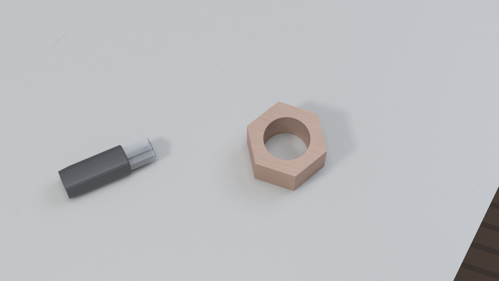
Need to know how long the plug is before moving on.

2 inches

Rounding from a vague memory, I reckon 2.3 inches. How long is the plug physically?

2 inches

